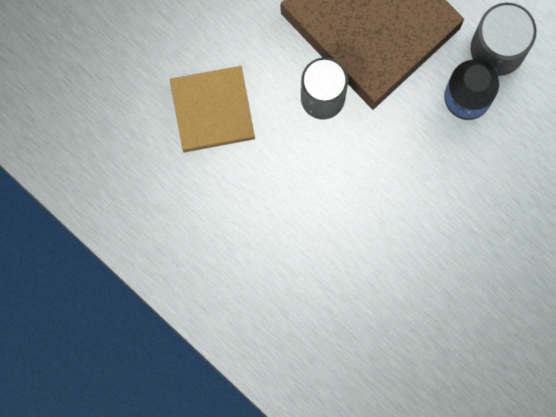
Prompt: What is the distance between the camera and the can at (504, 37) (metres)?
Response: 2.53m

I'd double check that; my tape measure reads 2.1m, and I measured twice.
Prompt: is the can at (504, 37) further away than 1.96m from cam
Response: yes

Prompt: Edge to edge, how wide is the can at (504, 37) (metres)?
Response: 0.05m

